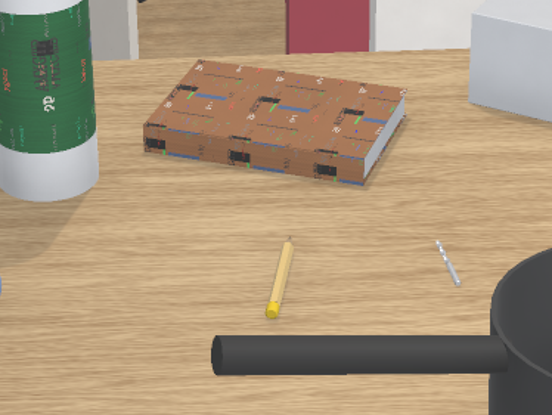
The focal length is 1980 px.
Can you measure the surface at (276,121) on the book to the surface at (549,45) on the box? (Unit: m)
0.22 m
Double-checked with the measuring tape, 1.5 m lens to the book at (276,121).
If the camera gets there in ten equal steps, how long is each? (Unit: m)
0.15 m
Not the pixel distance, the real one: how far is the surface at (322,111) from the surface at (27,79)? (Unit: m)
0.24 m
